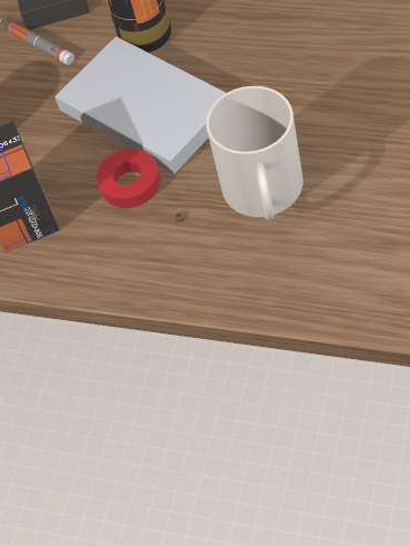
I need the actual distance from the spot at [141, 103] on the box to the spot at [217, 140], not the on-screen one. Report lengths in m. 0.14
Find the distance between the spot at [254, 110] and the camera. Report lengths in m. 1.33
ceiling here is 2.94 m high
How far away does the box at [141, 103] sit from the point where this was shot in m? 1.43
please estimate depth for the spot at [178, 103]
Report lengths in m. 1.42
